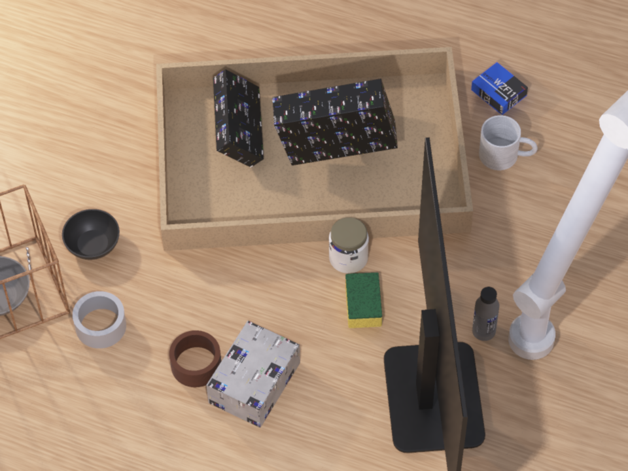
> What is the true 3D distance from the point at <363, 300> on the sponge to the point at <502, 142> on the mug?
~48 centimetres
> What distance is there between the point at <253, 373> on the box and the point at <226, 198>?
That's roughly 44 centimetres.
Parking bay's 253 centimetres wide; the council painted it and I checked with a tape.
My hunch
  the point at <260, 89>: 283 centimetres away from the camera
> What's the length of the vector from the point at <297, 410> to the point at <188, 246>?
It comes to 41 centimetres.
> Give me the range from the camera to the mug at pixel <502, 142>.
It's roughly 391 centimetres from the lens.
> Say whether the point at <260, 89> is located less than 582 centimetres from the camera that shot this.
Yes
